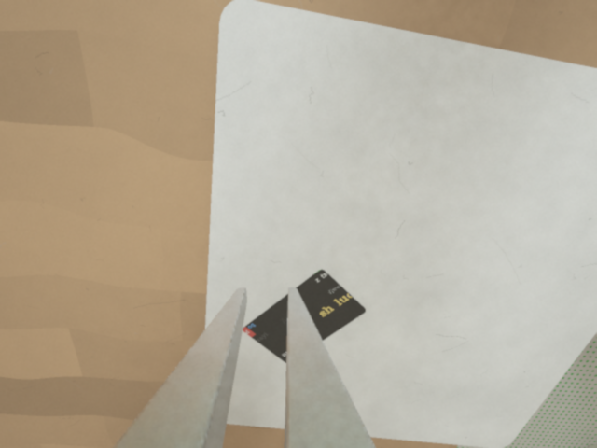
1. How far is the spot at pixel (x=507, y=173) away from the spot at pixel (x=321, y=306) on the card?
Measured in 3D, the distance from the spot at pixel (x=321, y=306) on the card to the spot at pixel (x=507, y=173) is 155 mm.
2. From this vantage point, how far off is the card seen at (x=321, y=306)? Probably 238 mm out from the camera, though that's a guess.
Measured from the camera, the card seen at (x=321, y=306) is 242 mm away.
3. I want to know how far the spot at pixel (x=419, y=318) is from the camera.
The spot at pixel (x=419, y=318) is at a depth of 250 mm.
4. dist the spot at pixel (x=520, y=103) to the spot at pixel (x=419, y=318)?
Between the spot at pixel (x=520, y=103) and the spot at pixel (x=419, y=318), the distance is 163 mm.
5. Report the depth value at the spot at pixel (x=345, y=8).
The spot at pixel (x=345, y=8) has a depth from the camera of 161 mm.
